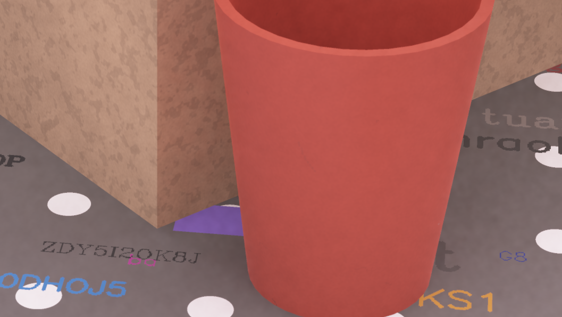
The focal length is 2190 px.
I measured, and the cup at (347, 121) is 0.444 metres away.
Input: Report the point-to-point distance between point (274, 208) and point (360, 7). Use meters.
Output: 0.054
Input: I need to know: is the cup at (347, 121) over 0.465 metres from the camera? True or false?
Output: false
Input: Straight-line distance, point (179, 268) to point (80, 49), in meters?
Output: 0.058
